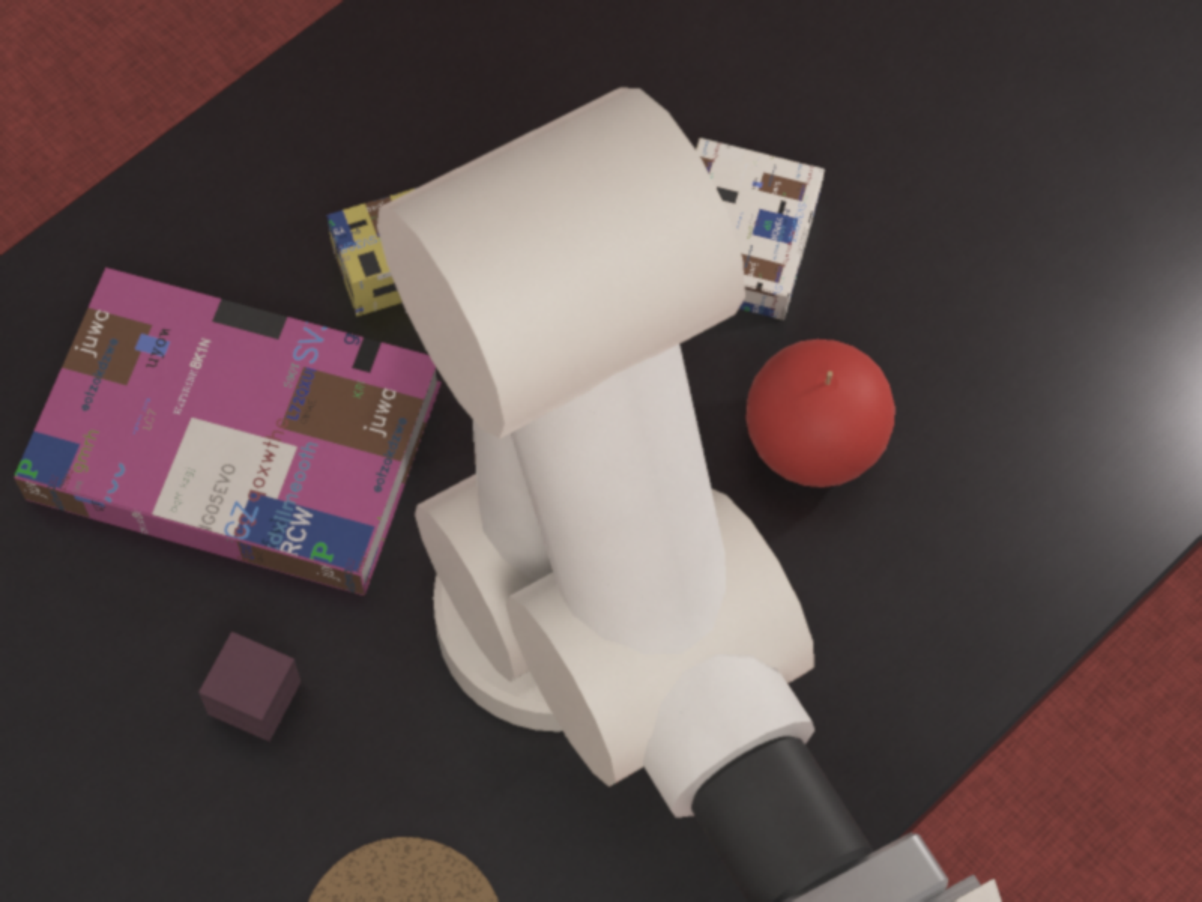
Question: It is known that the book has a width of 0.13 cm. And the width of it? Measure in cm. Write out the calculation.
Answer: 0.13 cm can't be right, so I'll go by the picture.
Distance ≈ 118.2 cm
Opposite edges: (195, 546), (261, 310)
Size in pixels = √((261 − 195)² + (546 − 310)²) = 245 px
Focal length ≈ 2290 px
True size = distance × size in pixels / focal length = 118.2 × 245 / 2290 = 12.6 cm
